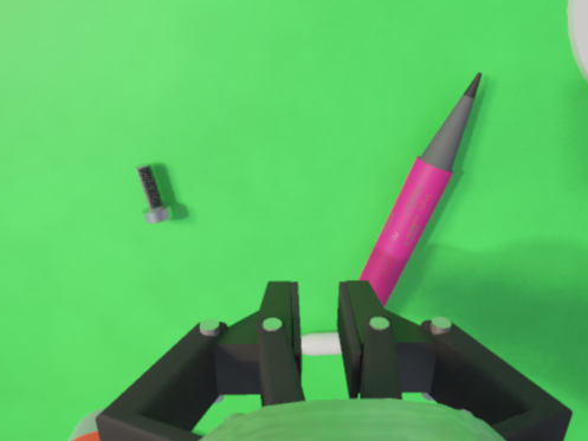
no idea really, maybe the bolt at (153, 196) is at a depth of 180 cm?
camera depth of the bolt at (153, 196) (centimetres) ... 18
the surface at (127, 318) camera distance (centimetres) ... 21
